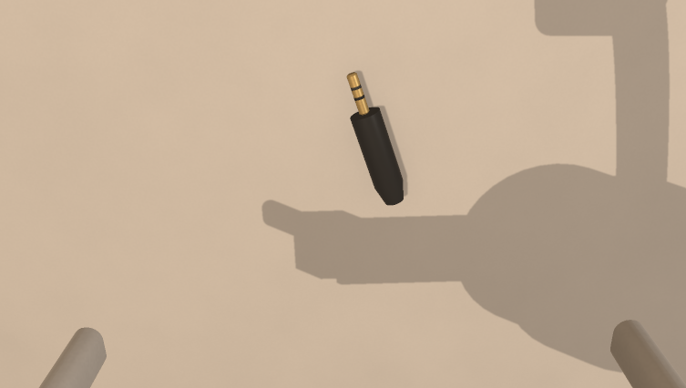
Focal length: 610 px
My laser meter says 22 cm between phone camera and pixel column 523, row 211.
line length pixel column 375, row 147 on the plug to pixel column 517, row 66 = 5.3 cm
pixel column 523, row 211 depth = 22 cm
